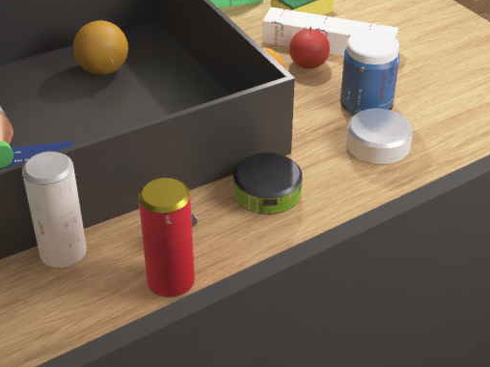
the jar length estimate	108 millimetres
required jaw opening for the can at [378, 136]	83 millimetres
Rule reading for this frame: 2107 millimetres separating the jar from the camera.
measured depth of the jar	2107 millimetres
